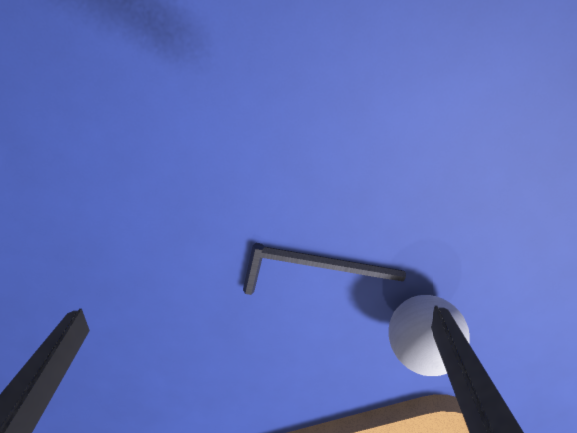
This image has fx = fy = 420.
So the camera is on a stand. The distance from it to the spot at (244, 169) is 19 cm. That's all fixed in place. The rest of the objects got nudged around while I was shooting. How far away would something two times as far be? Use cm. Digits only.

38

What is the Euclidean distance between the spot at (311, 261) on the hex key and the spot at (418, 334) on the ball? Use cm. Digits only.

6.2

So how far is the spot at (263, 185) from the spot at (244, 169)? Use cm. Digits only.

1.2

